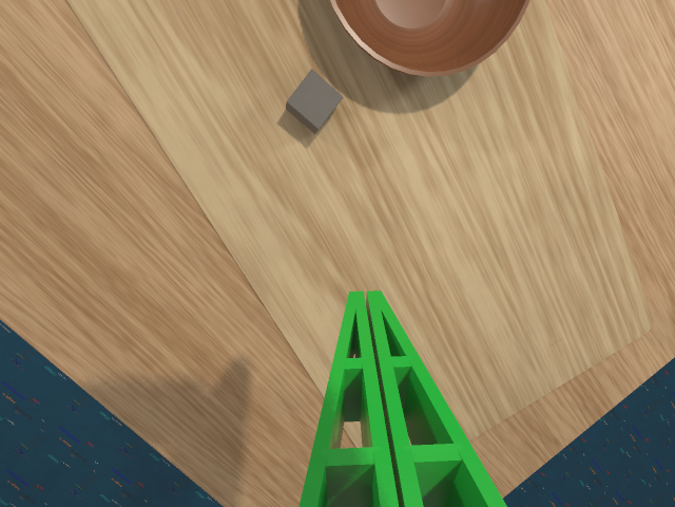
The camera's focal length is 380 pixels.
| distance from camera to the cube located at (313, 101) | 10 inches |
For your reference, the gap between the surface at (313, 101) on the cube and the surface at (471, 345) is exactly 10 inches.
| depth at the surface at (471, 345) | 14 inches |
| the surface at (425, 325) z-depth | 13 inches |
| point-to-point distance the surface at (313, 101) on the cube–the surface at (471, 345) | 10 inches |
